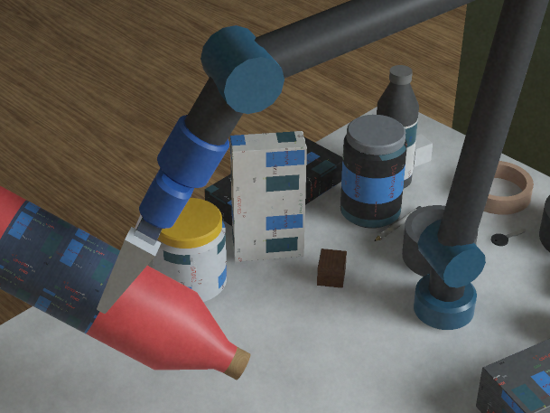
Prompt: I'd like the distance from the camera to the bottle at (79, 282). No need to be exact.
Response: 102 centimeters

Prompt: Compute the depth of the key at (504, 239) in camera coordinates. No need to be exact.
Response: 140 centimeters

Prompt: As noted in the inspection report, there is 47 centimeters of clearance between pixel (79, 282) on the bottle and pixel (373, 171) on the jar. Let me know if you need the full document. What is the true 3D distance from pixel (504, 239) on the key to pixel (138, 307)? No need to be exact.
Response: 57 centimeters

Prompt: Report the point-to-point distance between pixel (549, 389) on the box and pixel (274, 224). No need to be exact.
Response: 40 centimeters

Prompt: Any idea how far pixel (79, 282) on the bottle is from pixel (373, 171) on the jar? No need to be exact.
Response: 47 centimeters

